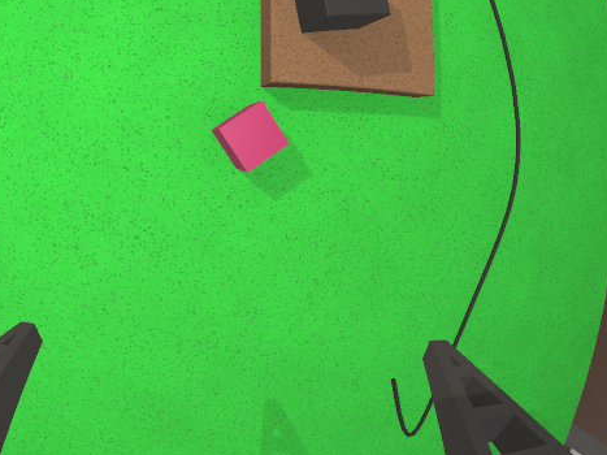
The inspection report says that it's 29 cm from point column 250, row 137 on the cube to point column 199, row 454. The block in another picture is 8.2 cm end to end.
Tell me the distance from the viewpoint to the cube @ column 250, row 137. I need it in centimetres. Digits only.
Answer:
26
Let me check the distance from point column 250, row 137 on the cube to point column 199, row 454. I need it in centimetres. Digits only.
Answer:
29
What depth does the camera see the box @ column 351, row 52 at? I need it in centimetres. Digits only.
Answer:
28
